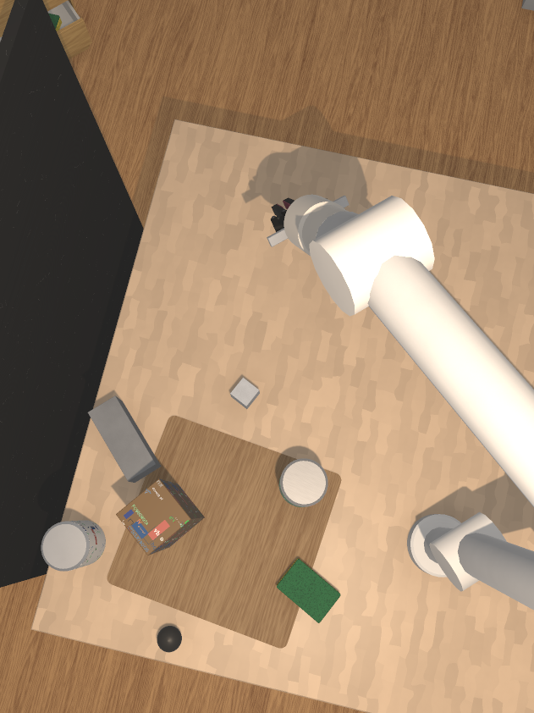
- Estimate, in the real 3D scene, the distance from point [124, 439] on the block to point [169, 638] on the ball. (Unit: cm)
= 32.2
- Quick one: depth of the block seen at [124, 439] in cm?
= 108.4
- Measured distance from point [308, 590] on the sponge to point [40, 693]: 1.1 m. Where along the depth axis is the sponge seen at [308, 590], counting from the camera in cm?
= 102
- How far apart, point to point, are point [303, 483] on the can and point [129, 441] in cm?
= 28.1
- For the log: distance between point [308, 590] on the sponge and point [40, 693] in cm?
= 110
